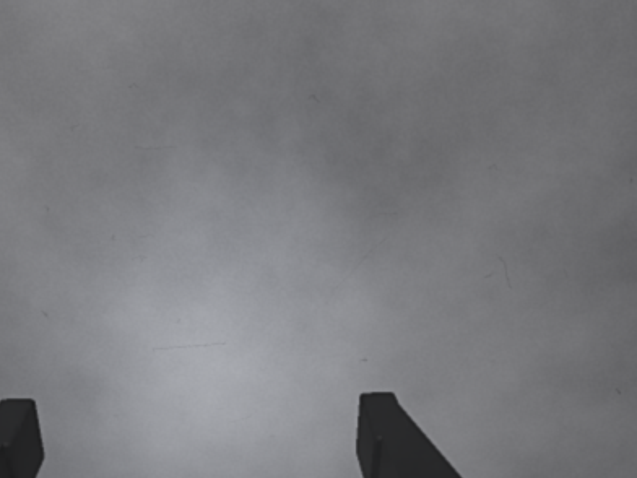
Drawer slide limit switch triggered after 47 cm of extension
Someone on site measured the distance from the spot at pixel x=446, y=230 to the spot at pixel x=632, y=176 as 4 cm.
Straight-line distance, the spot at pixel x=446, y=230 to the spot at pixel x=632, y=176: 4 cm.
